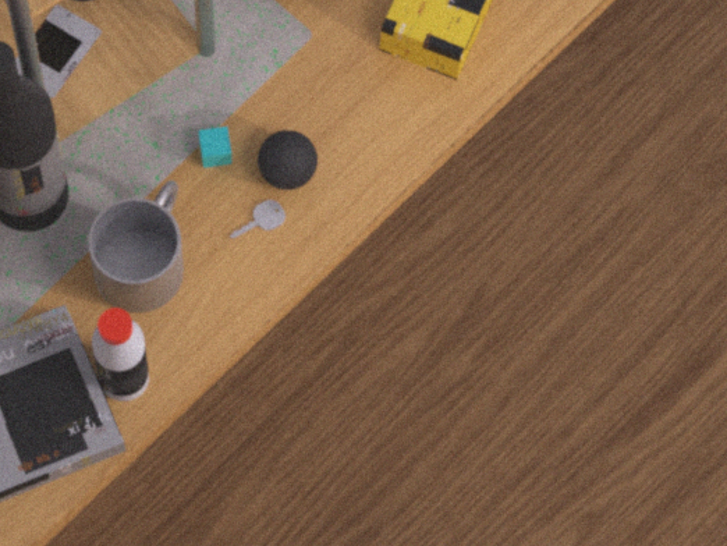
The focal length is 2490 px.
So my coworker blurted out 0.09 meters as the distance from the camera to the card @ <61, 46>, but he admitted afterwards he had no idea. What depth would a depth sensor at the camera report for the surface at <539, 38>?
2.43 meters

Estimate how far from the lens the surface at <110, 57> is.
2.4 meters

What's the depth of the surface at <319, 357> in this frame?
3.25 meters

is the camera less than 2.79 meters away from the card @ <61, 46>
Yes

